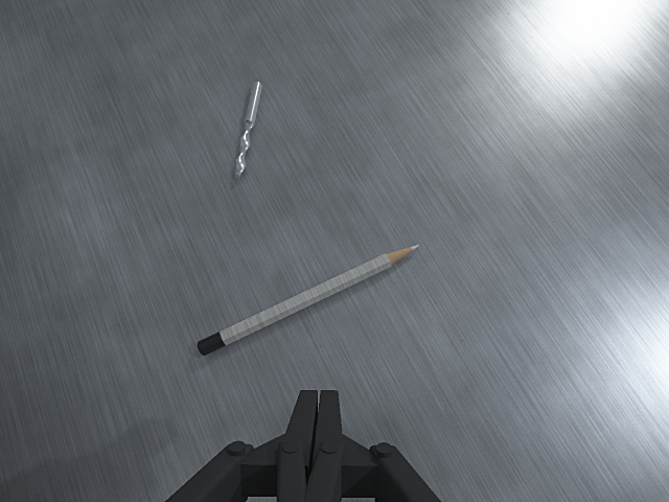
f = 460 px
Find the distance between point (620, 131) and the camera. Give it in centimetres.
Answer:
Around 29.9 centimetres.
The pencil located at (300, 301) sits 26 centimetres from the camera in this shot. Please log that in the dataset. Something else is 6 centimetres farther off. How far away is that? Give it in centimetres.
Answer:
Going by the figure you gave, it's 32 centimetres.
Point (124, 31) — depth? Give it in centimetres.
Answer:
The camera is 34.4 centimetres from point (124, 31).
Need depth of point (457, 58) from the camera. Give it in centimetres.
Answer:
That's 32.3 centimetres.
